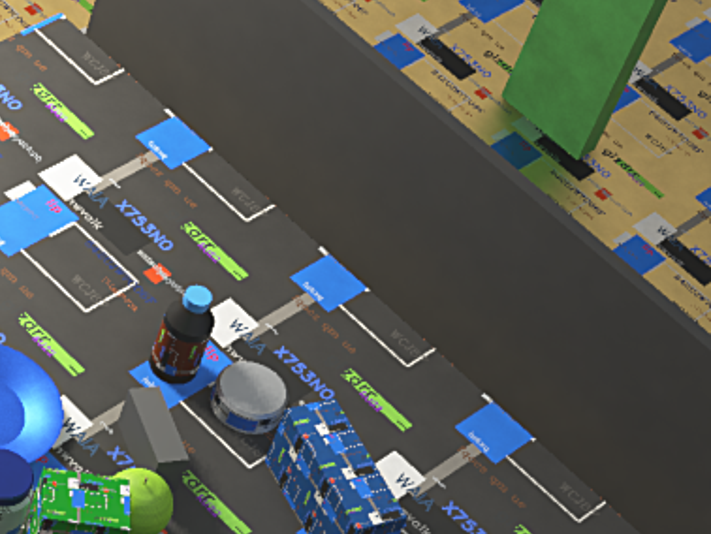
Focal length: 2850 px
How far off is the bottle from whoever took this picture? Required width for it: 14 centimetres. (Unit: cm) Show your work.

Physical size ~ 5.7 cm
Edge pixels: (160, 325), (208, 343)
Apparent size = sqrt((208 - 160)**2 + (343 - 325)**2) = 51 px
Distance = focal length * physical size / apparent size = 2850 * 5.7 / 51 = 318.5 cm
